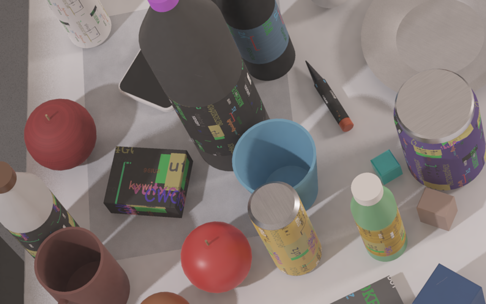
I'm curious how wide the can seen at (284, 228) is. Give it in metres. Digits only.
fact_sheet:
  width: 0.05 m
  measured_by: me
0.05

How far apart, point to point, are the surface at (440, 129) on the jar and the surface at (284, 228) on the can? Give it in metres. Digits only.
0.18

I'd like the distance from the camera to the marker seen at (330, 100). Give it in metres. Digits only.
1.59

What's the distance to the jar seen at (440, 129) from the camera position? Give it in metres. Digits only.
1.43

